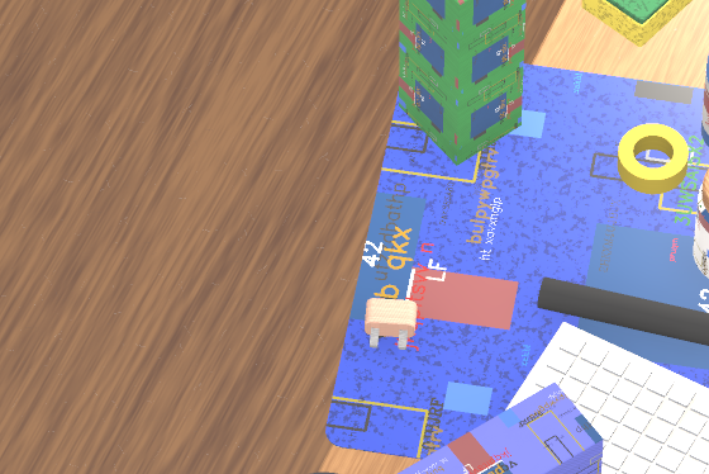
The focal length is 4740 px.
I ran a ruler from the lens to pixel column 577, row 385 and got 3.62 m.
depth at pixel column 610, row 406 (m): 3.61
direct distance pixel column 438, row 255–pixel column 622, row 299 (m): 0.16
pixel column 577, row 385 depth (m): 3.62
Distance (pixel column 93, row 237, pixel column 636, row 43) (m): 1.08
